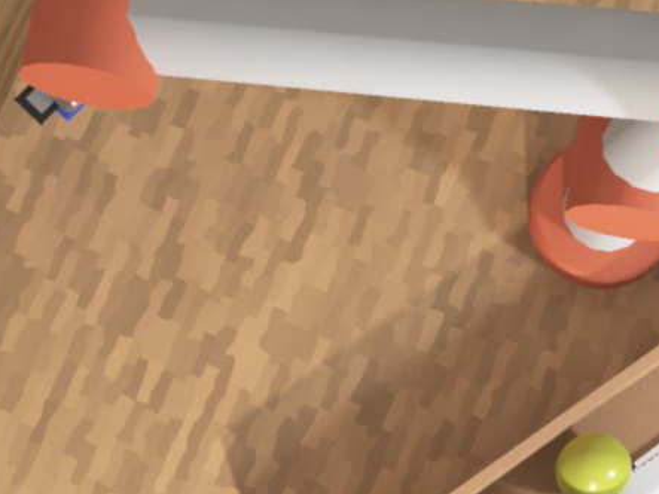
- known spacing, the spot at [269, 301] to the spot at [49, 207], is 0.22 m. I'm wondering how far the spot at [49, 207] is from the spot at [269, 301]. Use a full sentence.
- As the crow flies, the spot at [269, 301] to the spot at [49, 207] is 0.22 m.
